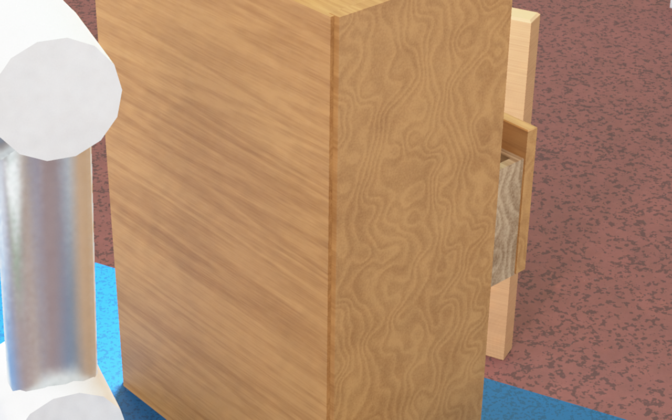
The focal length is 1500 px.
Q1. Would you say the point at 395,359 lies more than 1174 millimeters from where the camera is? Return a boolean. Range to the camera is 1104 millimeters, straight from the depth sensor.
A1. false

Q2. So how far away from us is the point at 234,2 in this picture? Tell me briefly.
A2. The camera is 998 millimeters from the point at 234,2.

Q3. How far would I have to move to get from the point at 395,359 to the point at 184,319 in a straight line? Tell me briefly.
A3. Straight line: 188 millimeters.

